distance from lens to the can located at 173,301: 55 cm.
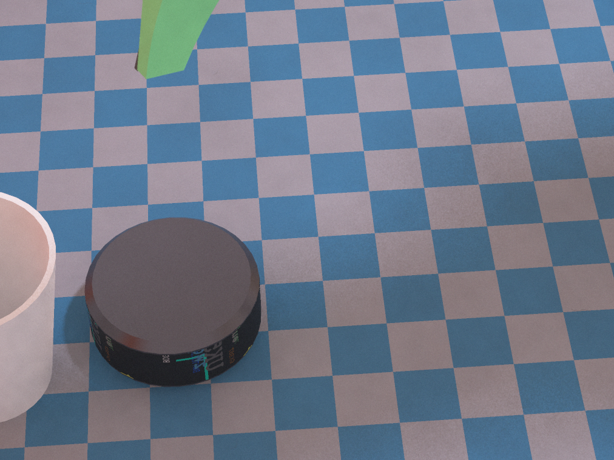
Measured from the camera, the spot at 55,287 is 58.7 cm away.
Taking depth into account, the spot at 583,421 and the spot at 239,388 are 11.9 cm apart.
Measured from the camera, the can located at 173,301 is 55 cm away.
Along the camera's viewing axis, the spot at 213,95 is 65.1 cm out.
